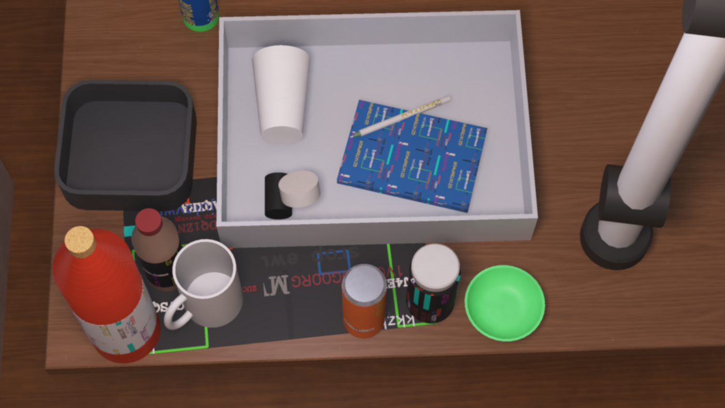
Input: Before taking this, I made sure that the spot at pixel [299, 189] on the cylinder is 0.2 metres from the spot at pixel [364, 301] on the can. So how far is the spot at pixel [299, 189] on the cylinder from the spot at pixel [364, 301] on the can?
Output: 0.2 metres
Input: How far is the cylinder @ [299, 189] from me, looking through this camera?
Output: 1.72 metres
